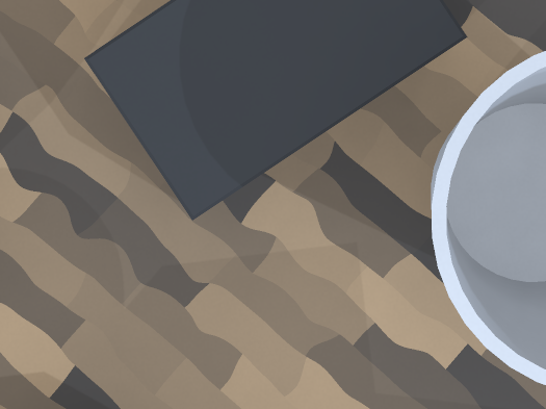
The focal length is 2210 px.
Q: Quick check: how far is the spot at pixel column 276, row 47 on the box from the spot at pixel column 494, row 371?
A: 10.8 centimeters
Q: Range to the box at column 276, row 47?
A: 51.3 centimeters
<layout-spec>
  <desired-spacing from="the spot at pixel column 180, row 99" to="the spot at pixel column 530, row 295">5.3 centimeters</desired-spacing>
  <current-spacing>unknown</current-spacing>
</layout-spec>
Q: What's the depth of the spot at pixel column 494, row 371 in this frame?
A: 56.2 centimeters
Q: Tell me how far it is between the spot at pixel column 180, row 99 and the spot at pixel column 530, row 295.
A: 9.9 centimeters
